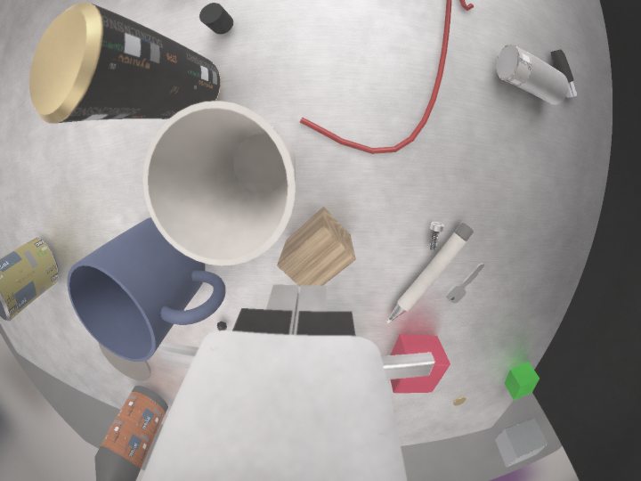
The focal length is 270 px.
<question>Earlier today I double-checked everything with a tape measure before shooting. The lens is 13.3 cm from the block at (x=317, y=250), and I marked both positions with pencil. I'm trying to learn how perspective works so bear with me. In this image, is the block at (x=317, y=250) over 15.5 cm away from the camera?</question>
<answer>Nope</answer>
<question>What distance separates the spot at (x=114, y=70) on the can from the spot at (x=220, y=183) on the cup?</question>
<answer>Roughly 8.5 cm</answer>
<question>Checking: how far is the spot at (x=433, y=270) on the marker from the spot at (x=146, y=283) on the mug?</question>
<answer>Roughly 17.1 cm</answer>
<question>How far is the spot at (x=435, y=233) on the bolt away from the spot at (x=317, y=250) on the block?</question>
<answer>Roughly 8.1 cm</answer>
